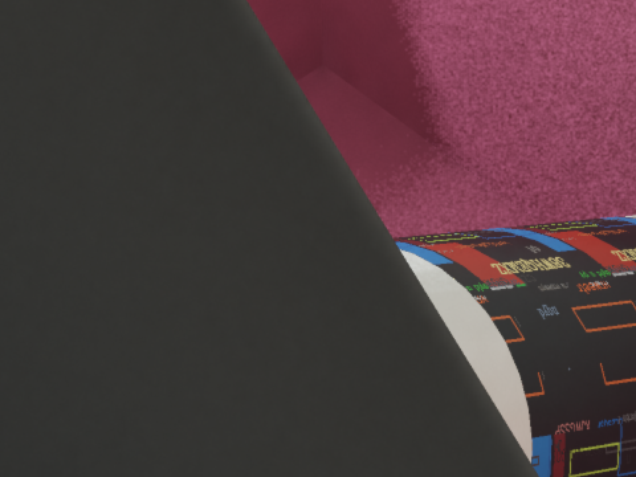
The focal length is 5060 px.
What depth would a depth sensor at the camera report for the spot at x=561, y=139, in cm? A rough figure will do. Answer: Roughly 132 centimeters
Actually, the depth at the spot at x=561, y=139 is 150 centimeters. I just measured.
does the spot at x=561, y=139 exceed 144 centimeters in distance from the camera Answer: Yes
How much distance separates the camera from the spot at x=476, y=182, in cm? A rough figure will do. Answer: Roughly 155 centimeters
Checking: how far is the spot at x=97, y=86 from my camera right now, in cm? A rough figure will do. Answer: Roughly 56 centimeters
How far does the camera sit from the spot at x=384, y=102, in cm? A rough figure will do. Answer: Roughly 157 centimeters
